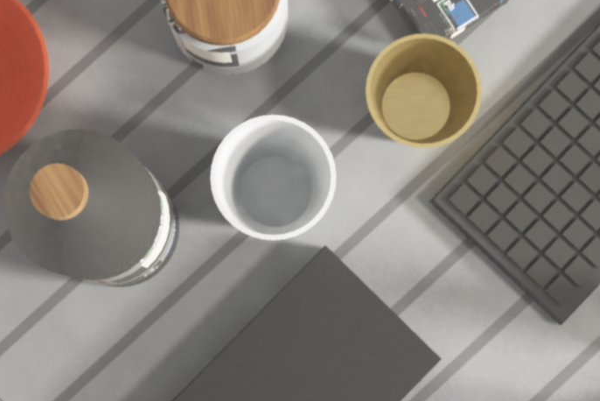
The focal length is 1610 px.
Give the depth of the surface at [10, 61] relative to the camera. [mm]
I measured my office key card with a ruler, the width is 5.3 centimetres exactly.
I'd estimate 1189 millimeters.
